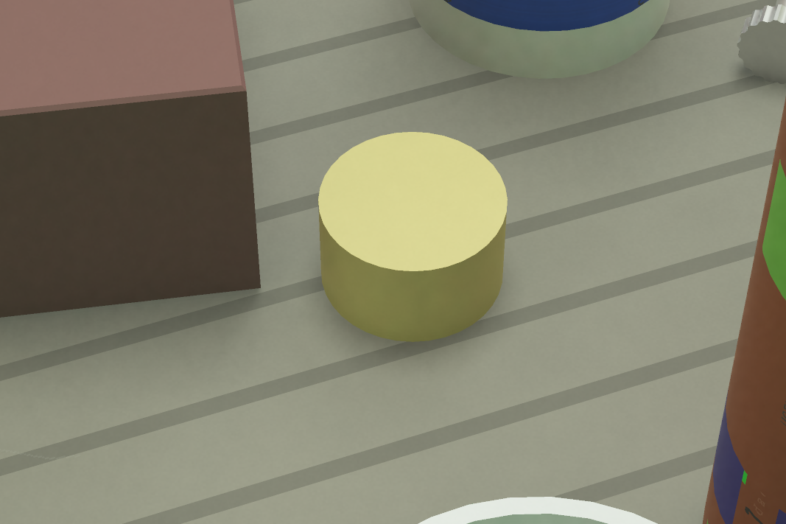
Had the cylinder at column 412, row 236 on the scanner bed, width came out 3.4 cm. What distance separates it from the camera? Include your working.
Real span = 3.4 cm (your figure)
Edges: (320, 236), (504, 236)
Span in the image = 504 − 320 = 184 px
Focal length ≈ 2090 px
Distance from the camera = focal length × real span / span in the image = 2090 × 3.4 / 184 = 38.6 cm
